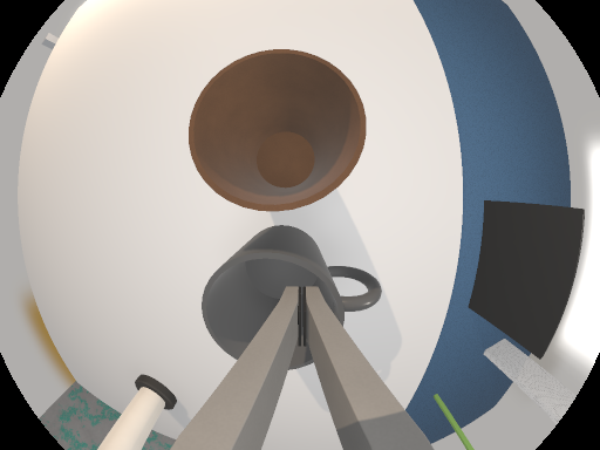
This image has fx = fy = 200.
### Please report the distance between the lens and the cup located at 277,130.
I'd estimate 17.2 cm.

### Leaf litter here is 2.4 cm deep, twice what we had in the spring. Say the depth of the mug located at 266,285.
Roughly 19.6 cm.

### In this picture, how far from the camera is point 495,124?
Depth: 94.8 cm.

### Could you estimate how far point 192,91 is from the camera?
Looks like 17.1 cm.

